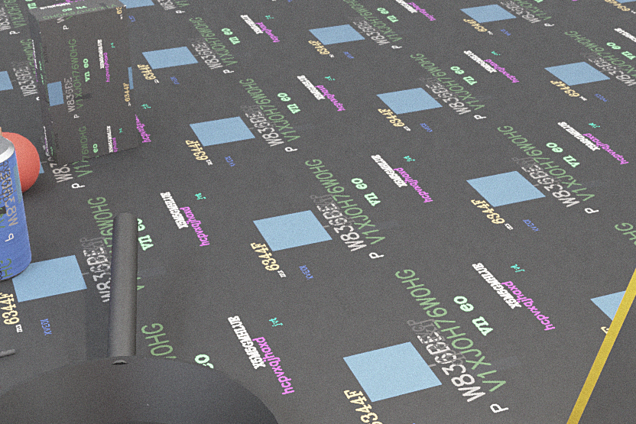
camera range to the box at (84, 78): 117.4cm
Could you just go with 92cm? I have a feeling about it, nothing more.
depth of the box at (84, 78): 117.4cm
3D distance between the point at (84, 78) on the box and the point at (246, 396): 49.6cm
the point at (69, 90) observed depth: 117.1cm
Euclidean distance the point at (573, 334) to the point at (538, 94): 49.9cm
